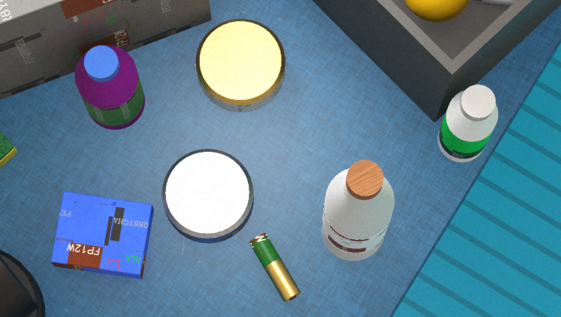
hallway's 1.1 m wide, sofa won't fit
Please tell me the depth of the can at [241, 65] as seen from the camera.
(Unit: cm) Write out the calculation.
Real size ≈ 8.4 cm
Opposite edges: (196, 65), (285, 65)
Size in the image = 285 - 196 = 89 px
Focal length ≈ 1690 px
Depth = focal length · real size / size in the image = 1690 · 8.4 / 89 = 159.5 cm
